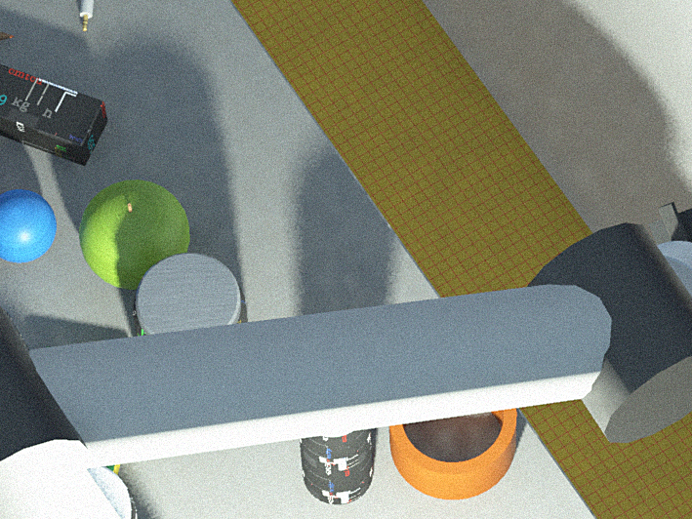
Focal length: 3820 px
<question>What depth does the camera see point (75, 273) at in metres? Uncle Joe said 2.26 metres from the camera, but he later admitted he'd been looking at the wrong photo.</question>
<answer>2.95</answer>
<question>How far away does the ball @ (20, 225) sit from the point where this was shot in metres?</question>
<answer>2.91</answer>
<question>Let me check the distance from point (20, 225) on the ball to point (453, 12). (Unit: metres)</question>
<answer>0.89</answer>
